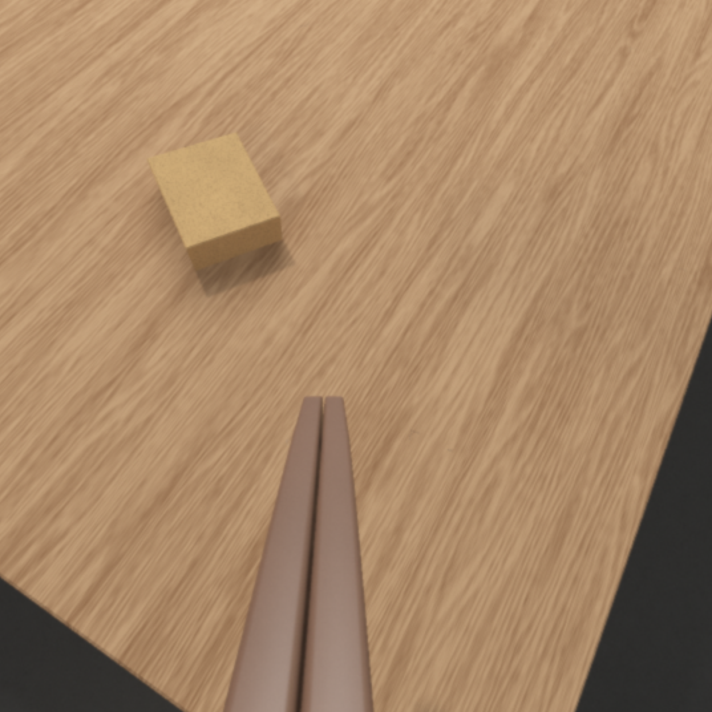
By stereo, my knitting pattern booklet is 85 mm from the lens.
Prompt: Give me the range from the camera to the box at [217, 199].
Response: 282 mm

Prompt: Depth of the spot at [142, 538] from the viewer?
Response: 238 mm

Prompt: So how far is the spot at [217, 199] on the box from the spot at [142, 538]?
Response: 193 mm

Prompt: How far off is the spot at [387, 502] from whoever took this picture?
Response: 255 mm

